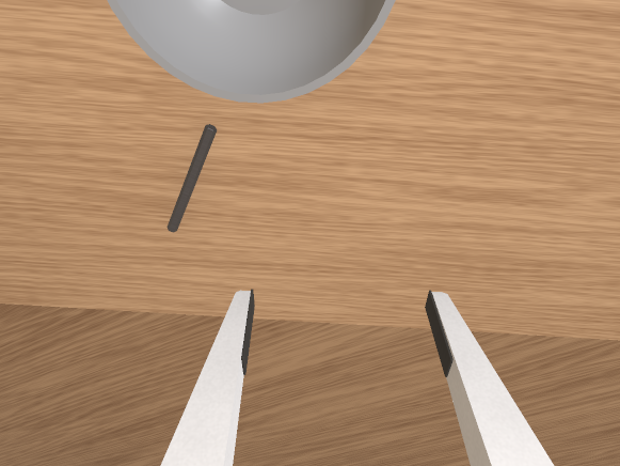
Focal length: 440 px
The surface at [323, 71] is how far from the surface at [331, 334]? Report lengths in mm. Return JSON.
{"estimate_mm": 187}

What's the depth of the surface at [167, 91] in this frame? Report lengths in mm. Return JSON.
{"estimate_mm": 197}

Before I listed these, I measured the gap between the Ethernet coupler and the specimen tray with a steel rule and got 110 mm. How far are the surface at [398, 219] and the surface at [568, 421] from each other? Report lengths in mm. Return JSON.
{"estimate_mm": 261}

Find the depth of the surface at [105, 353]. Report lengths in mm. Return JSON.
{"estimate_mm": 306}

